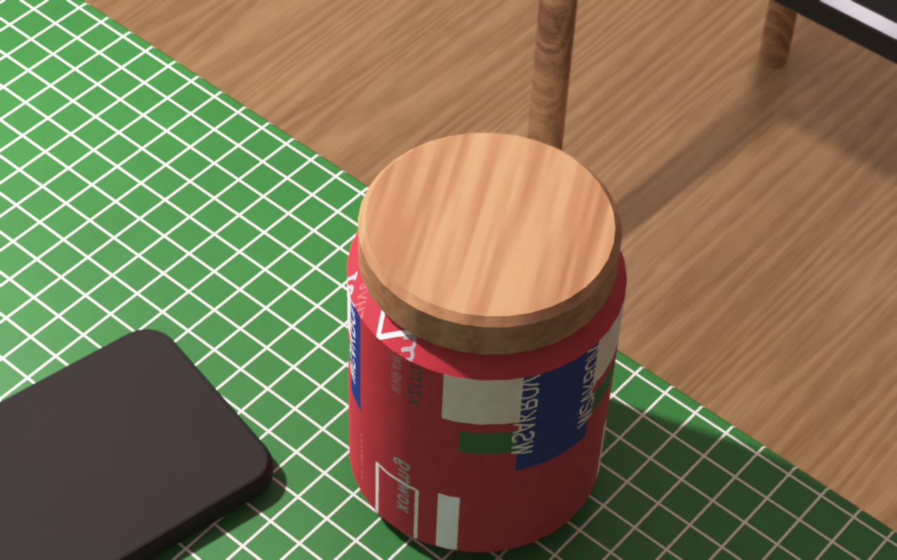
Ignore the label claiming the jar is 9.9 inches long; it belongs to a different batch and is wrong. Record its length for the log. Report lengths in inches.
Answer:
4.8 inches or so.
